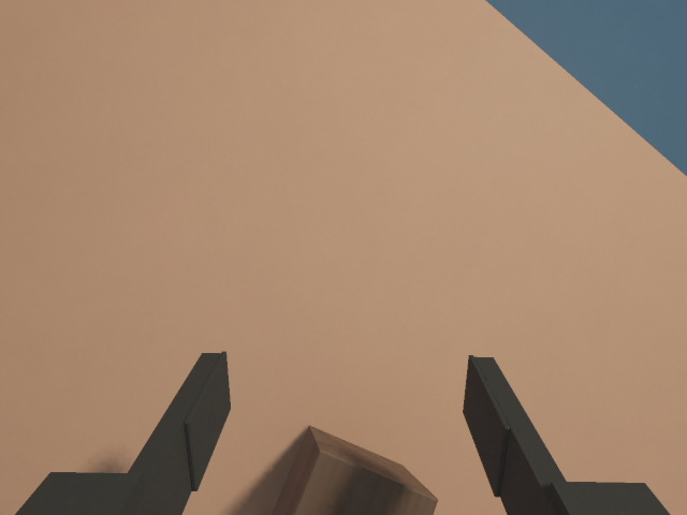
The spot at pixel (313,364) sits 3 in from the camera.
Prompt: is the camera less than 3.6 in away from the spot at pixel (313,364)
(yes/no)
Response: yes

